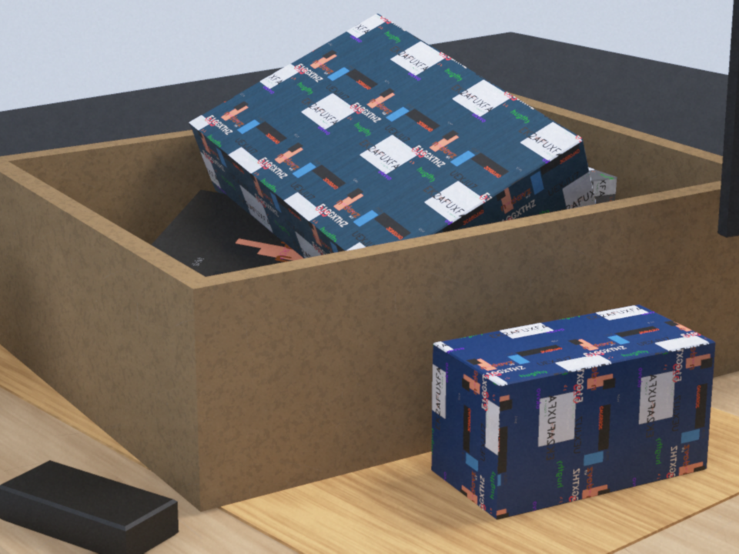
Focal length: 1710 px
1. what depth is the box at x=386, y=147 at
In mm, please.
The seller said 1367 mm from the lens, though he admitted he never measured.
1026 mm
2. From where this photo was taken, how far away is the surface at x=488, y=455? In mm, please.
858 mm
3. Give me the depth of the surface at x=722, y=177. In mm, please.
943 mm
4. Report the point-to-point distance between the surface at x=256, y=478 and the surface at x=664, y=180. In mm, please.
376 mm
